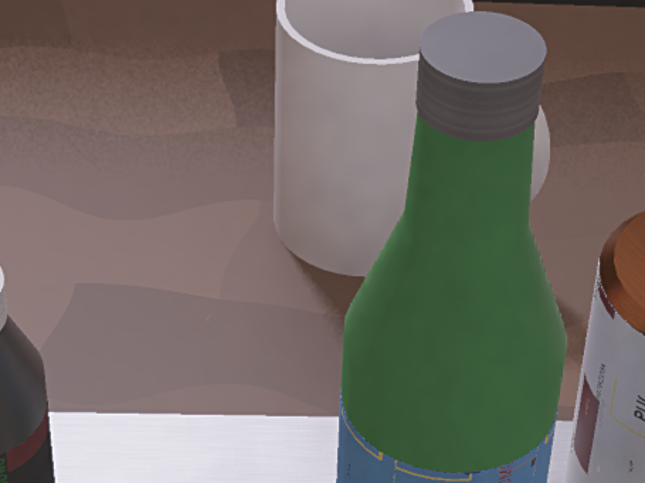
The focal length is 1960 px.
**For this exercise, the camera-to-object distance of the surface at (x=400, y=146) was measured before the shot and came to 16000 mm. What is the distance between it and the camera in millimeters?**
16000 mm can't be right. It looks like about 720 mm.

